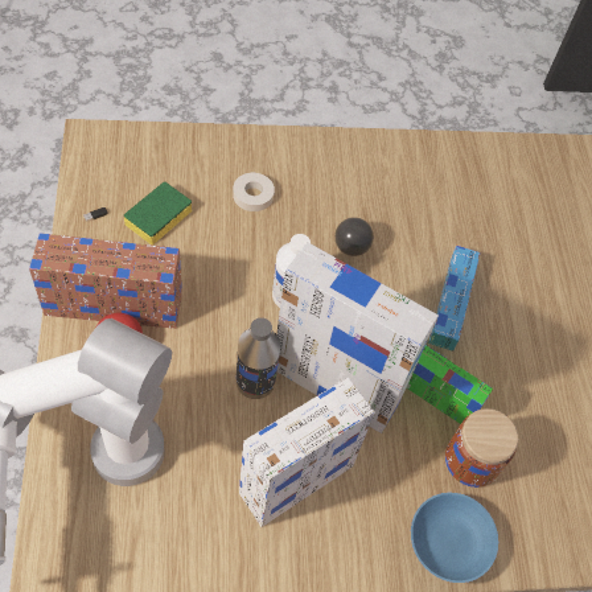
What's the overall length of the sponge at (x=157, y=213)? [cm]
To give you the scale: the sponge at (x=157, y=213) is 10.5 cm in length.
10.5 cm

